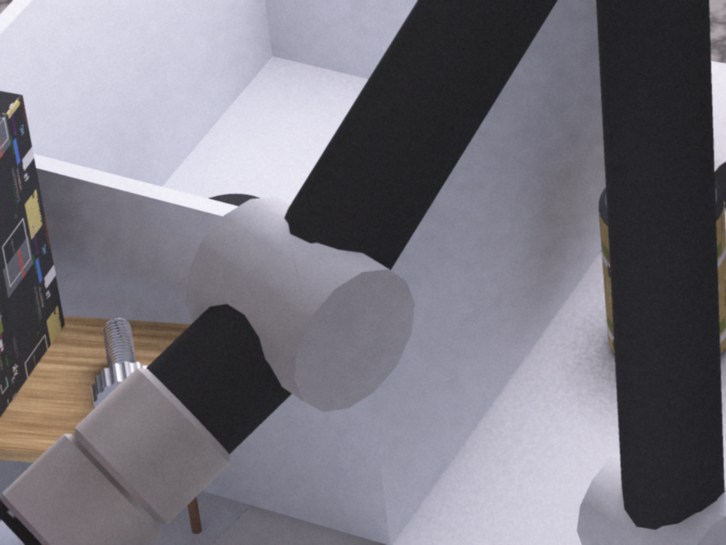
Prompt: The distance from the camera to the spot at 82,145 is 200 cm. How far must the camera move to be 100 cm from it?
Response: 100 cm

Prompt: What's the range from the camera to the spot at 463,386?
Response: around 190 cm

